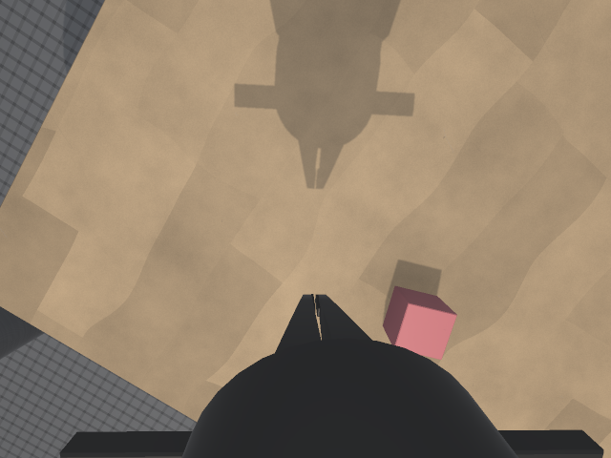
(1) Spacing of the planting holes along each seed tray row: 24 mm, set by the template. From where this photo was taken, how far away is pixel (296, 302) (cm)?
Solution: 23.3 cm.
